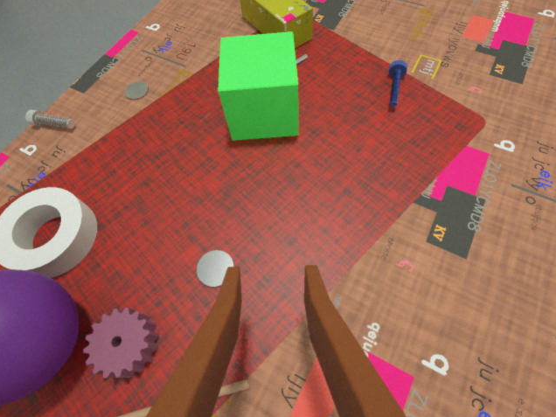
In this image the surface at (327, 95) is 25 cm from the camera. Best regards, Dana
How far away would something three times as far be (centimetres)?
75 cm
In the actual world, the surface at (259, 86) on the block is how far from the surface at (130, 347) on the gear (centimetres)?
approx. 15.4 cm
